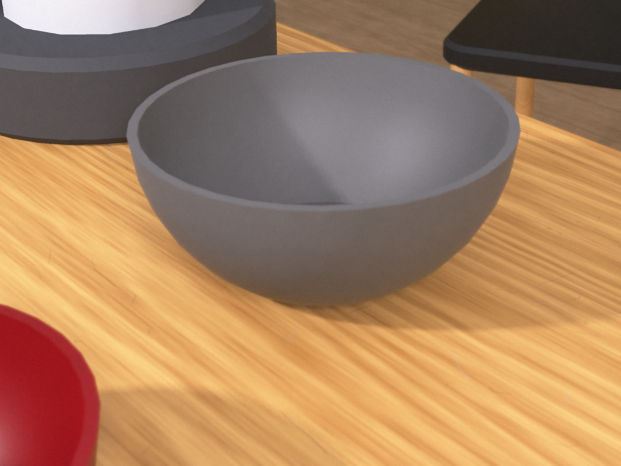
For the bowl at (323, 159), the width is 10.1 cm.
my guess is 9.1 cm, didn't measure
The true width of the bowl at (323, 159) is 10.1 cm.
